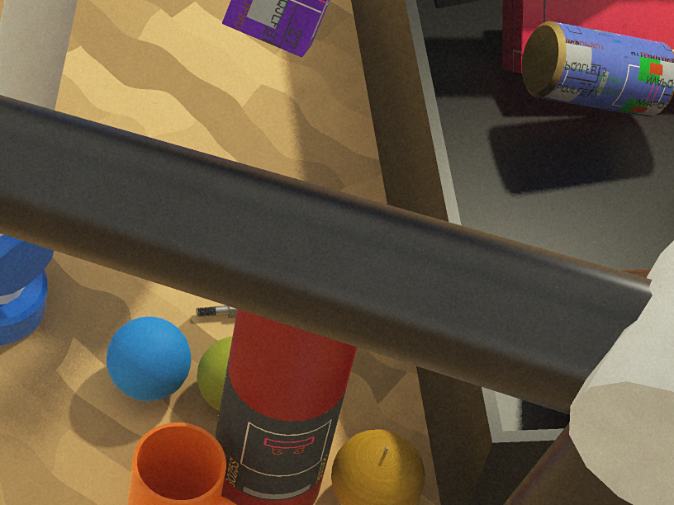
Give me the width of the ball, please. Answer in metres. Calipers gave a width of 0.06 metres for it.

0.06 metres

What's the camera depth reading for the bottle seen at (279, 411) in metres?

1.4 metres

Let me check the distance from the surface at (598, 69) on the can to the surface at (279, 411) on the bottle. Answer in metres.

0.44 metres

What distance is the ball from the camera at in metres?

1.53 metres

